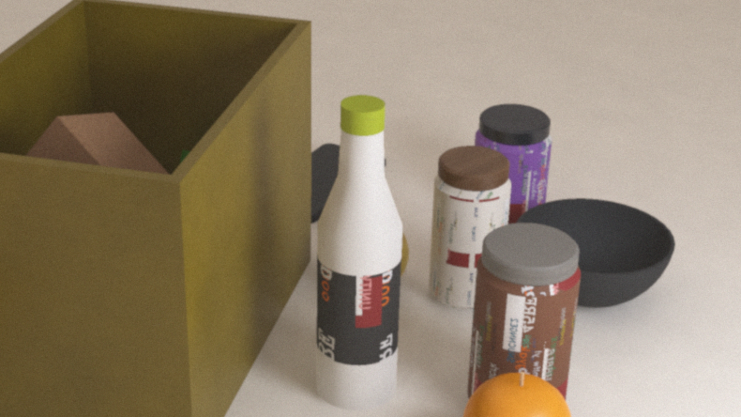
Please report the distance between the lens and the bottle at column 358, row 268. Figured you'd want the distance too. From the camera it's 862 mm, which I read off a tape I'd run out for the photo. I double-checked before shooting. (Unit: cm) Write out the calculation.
Distance from the camera: about 86.2 cm (as stated)
There's nothing to calculate: the depth is 86.2 cm.
